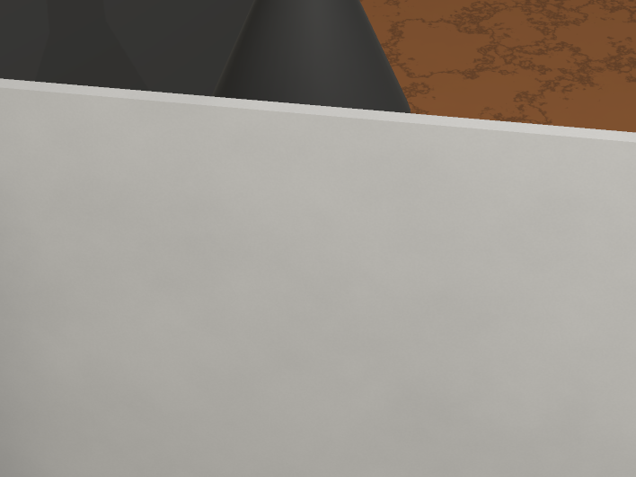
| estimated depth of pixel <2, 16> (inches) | 34 |
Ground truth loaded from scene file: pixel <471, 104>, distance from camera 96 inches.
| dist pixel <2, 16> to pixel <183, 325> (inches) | 16 |
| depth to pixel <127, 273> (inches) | 20 |
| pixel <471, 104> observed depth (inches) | 96 |
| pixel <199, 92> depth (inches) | 39 |
